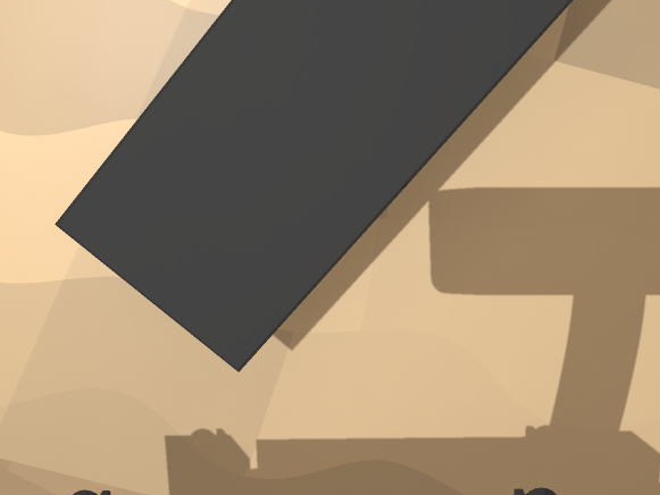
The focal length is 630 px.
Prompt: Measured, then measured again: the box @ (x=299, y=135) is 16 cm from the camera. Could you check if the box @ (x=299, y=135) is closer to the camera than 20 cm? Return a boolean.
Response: true

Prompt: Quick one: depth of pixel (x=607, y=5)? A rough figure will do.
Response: 19 cm

